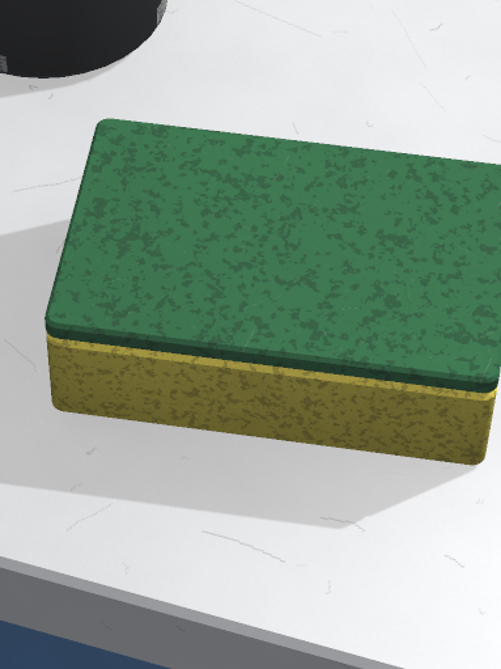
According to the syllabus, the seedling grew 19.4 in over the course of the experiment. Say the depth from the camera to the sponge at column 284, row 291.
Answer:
Approximately 21.6 in.
